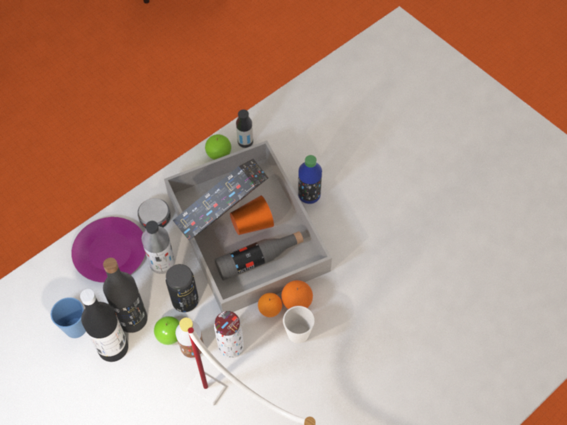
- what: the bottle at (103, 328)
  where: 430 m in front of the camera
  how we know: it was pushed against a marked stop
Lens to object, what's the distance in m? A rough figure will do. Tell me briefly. 430 m can't be right. It looks like about 1.8 m.
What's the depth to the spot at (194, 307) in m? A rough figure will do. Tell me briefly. It's about 2.1 m away.
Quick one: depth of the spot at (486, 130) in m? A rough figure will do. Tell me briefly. Roughly 2.4 m from the viewpoint.
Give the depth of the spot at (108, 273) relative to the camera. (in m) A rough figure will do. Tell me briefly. 1.8 m, roughly.
